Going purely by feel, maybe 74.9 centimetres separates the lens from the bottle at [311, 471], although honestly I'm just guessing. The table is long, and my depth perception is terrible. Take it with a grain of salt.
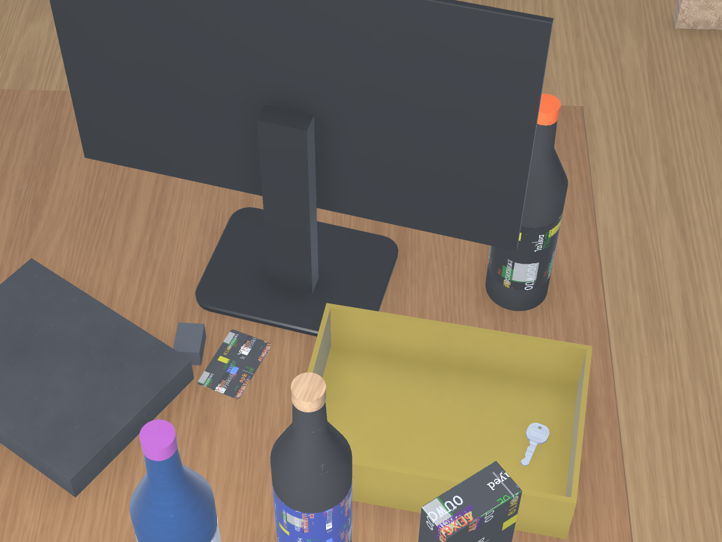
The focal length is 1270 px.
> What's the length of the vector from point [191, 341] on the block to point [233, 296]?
Around 9.1 centimetres.
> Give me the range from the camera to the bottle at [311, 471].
Around 114.1 centimetres.
